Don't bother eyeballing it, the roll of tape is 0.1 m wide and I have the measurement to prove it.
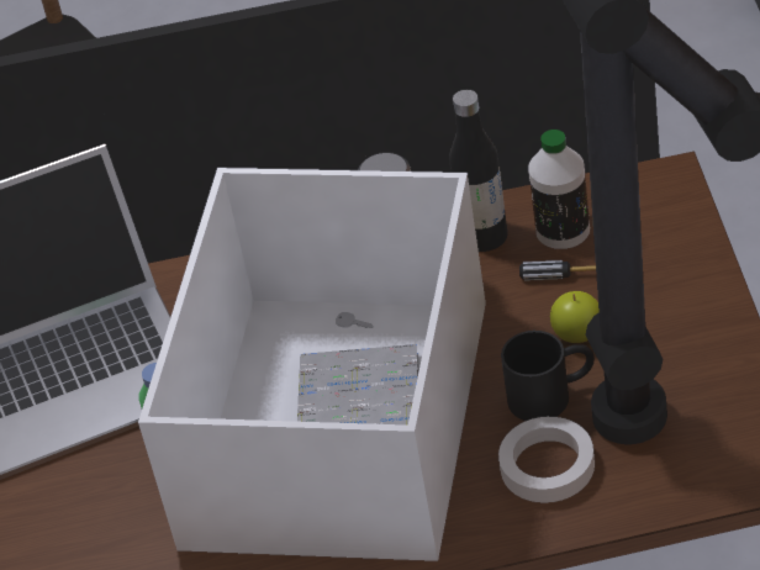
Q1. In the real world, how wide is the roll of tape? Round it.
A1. 0.1 m

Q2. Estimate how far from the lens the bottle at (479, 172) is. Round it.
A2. roughly 2.7 m

